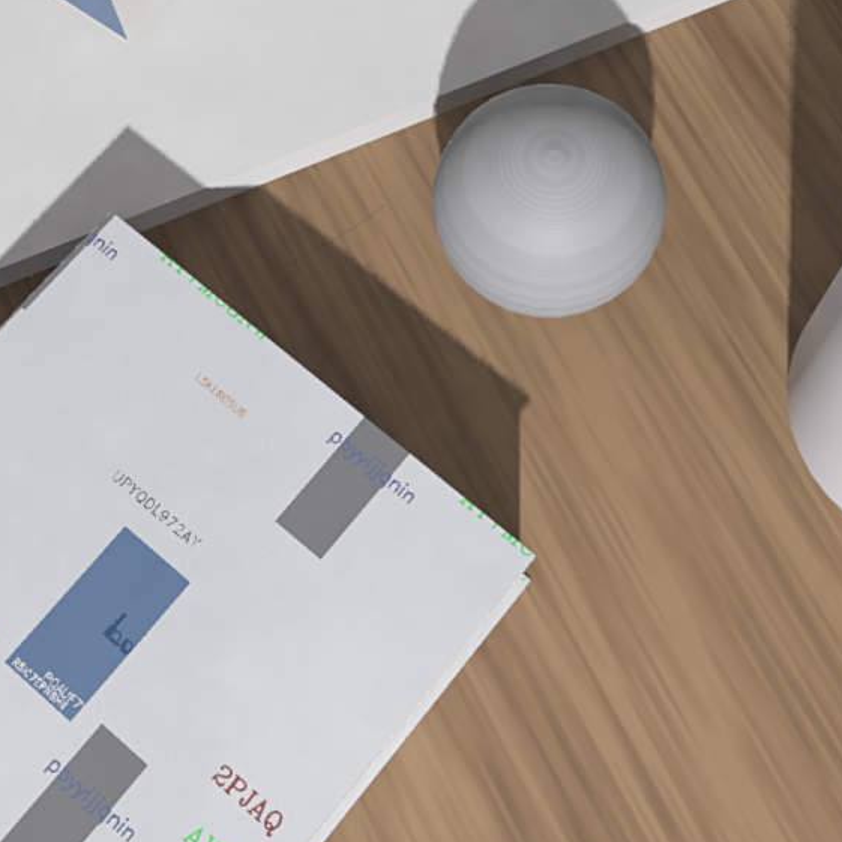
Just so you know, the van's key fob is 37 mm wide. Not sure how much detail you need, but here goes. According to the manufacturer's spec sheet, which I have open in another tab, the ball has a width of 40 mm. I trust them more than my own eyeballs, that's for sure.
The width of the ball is 40 mm.
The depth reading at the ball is 288 mm.
